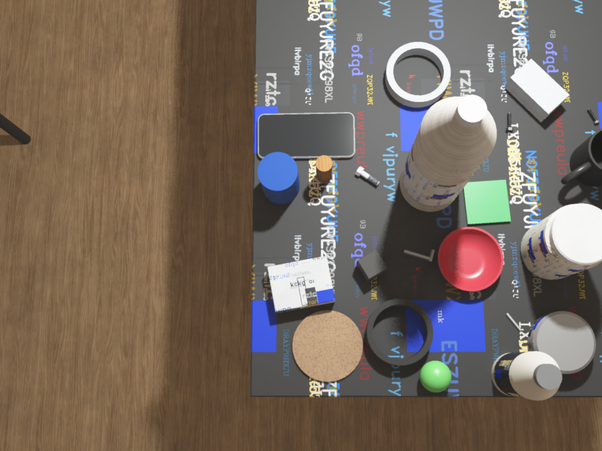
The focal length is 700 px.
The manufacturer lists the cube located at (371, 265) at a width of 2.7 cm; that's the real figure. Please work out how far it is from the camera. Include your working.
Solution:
Actual size ≈ 2.7 cm (your figure)
Edge pixels: (361, 271), (382, 259)
Apparent size = √((382 − 361)² + (271 − 259)²) = 24 px
Distance from the camera = focal length × actual size ÷ apparent size = 700 × 2.7 ÷ 24 = 78.8 cm
